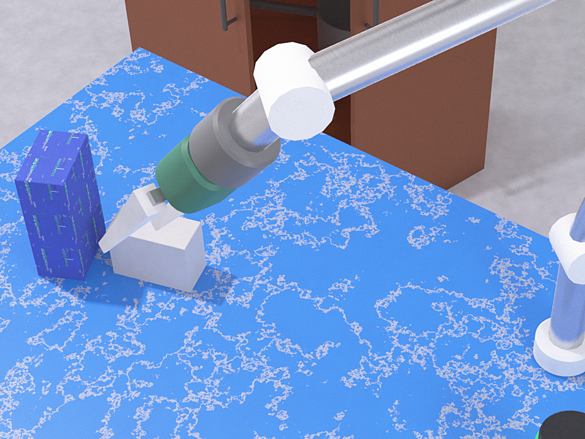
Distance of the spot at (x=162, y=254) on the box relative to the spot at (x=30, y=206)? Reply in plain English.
Somewhere around 0.173 metres.

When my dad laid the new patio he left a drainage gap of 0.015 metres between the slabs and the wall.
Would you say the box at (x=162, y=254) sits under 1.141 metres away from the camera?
No.

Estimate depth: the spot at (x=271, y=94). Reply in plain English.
I'd estimate 1.008 metres.

